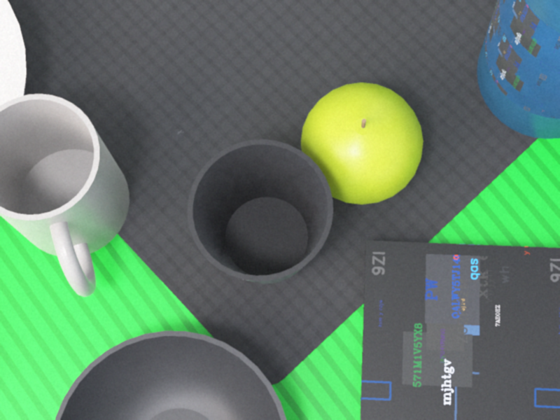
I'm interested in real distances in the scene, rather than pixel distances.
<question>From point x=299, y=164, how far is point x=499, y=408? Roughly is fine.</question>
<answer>The distance is about 18 cm.</answer>
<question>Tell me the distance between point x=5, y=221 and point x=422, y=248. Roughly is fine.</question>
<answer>26 cm</answer>
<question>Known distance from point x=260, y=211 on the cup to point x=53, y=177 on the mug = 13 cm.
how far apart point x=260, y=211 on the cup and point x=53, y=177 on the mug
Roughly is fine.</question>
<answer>The answer is 13 cm.</answer>
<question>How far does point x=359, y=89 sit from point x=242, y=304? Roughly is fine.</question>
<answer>Straight line: 15 cm.</answer>
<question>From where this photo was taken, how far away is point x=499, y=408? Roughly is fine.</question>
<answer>The depth is 66 cm.</answer>
